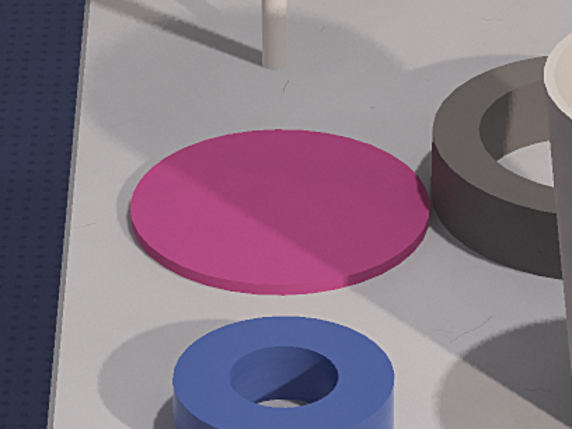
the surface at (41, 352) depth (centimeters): 249.8
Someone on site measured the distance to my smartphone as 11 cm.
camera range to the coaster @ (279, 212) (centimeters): 111.8
